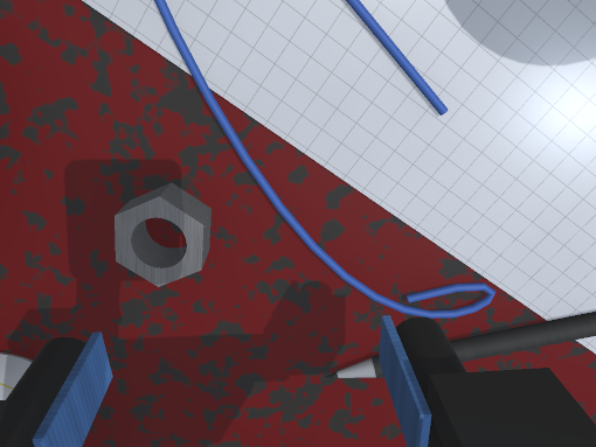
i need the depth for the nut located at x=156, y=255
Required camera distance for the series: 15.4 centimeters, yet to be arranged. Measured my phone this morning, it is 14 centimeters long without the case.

About 16.9 centimeters.

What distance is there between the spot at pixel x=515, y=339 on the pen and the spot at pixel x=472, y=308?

About 2.2 centimeters.

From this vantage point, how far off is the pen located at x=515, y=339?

About 18.5 centimeters.

